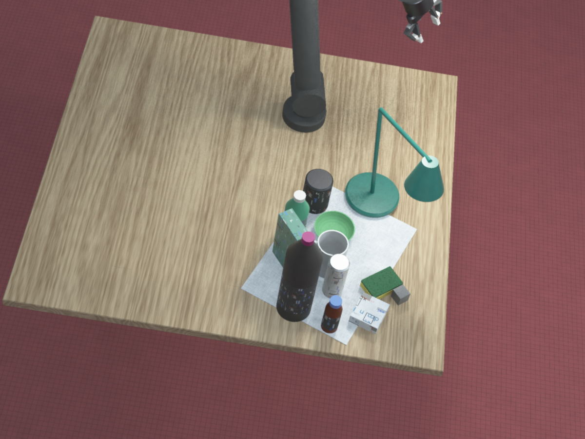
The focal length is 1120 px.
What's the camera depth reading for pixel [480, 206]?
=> I'd say 3.86 m.
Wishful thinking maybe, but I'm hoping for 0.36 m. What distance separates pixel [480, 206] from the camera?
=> Looks like 3.86 m.
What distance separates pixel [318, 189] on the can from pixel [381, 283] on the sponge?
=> ~0.29 m
